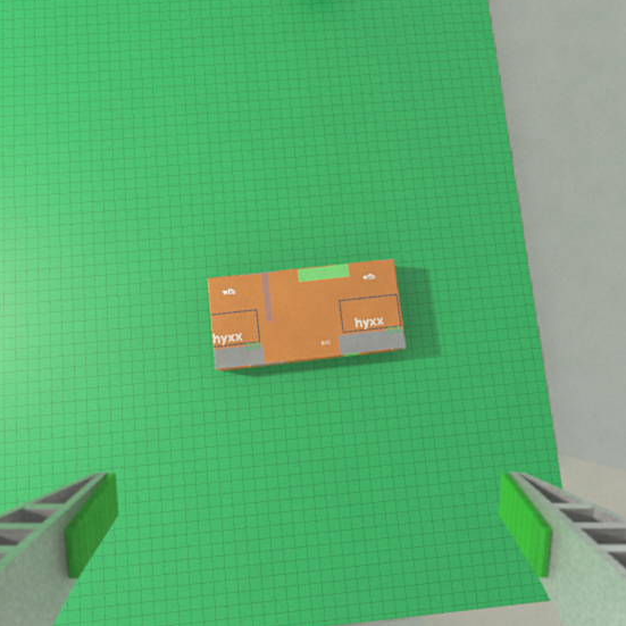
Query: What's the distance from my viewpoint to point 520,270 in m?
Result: 0.413 m
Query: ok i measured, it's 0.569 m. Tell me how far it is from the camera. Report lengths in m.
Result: 0.569 m
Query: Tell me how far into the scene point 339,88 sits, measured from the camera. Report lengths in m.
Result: 0.593 m
